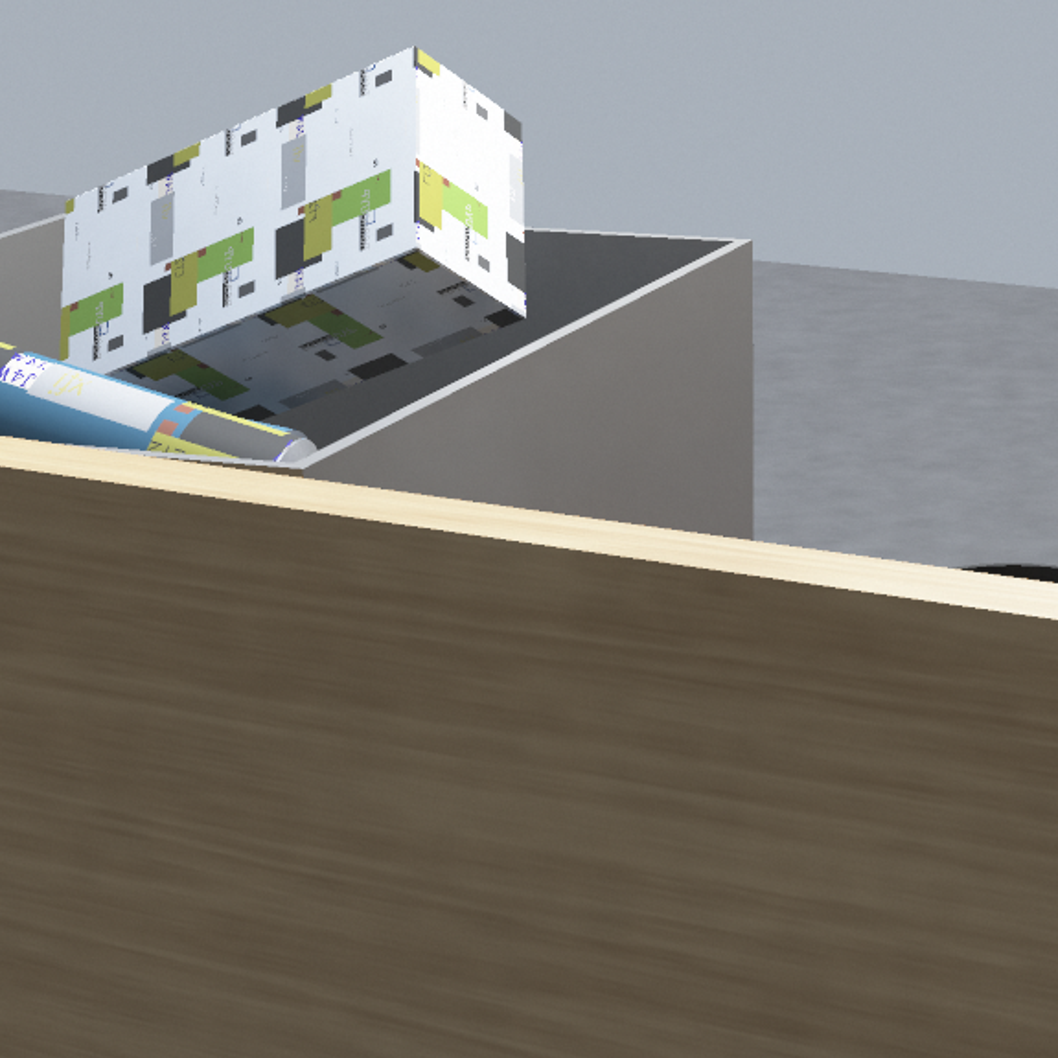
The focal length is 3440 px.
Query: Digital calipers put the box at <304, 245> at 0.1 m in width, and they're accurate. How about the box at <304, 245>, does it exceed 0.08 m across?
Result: Yes.
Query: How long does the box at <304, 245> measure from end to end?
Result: It's 0.18 m long.
